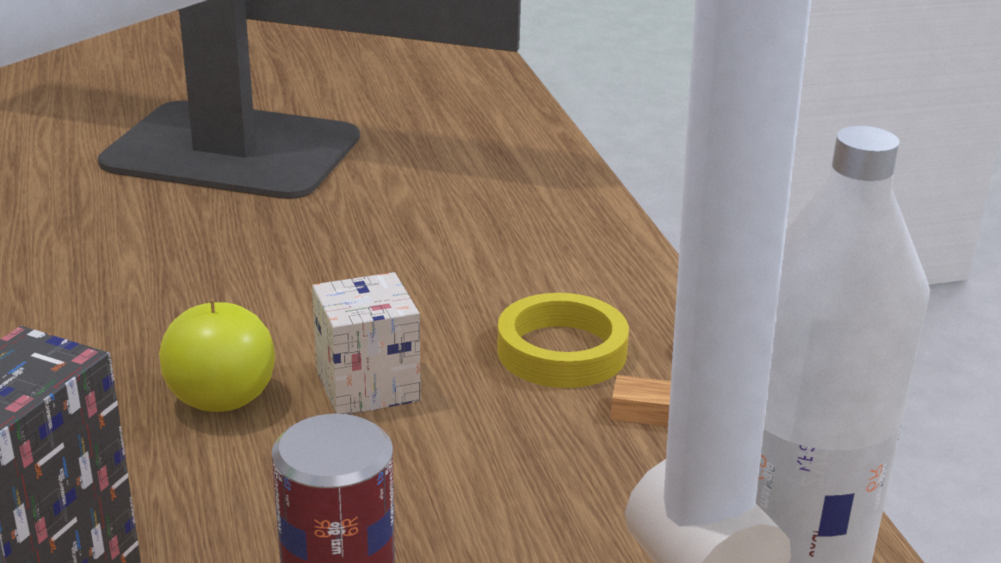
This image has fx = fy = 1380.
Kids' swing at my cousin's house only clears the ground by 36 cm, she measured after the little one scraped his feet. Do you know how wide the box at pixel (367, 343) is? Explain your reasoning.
Depth ≈ 98.9 cm
Opposite edges: (316, 351), (419, 336)
Apparent size = √((419 - 316)² + (351 - 336)²) = 104 px
Actual size = depth × apparent size / focal length = 98.9 × 104 / 1380 = 7.5 cm
